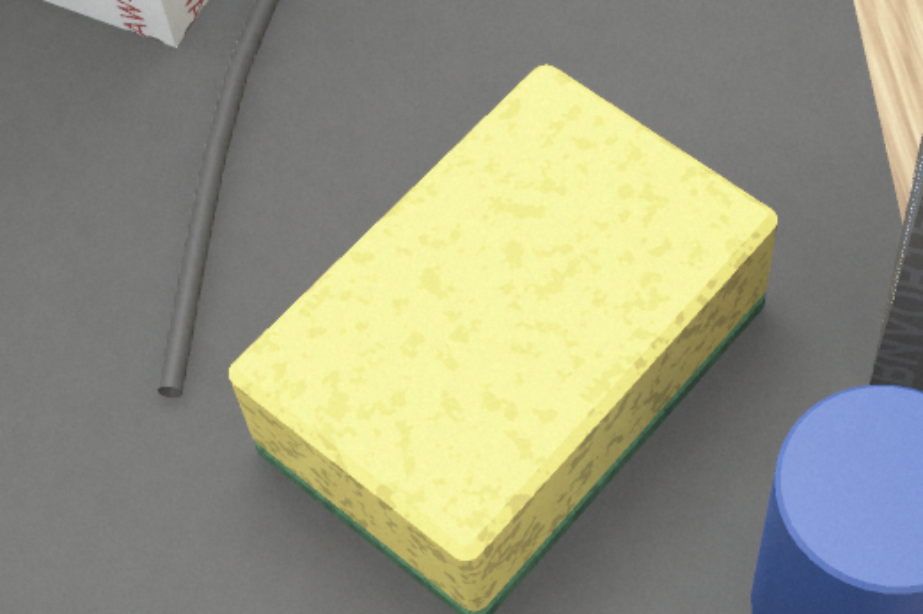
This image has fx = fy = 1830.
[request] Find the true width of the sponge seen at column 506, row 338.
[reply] Approx. 66 mm
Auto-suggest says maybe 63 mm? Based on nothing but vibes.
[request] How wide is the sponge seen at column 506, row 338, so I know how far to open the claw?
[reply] Approx. 66 mm
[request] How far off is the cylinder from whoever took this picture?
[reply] Approx. 294 mm
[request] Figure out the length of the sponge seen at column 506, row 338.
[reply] Approx. 96 mm
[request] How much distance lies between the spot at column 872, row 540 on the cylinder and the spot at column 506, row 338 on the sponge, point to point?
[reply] Approx. 81 mm
